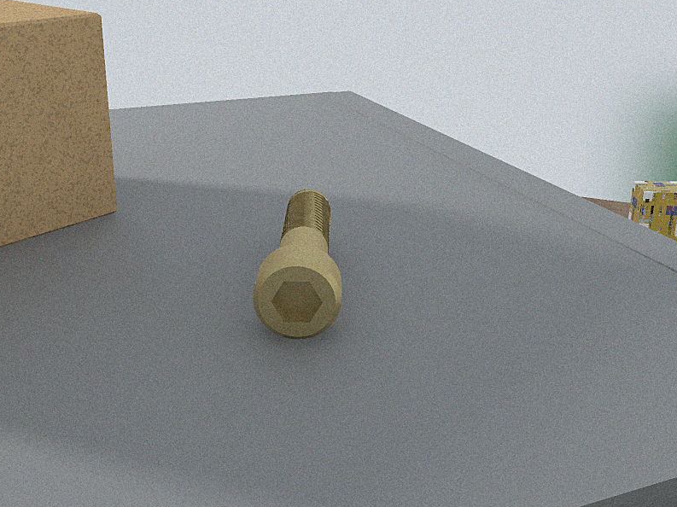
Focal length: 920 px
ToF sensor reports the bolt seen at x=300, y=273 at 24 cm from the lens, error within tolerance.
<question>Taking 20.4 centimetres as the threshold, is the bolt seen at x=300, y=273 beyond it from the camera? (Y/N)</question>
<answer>Y</answer>
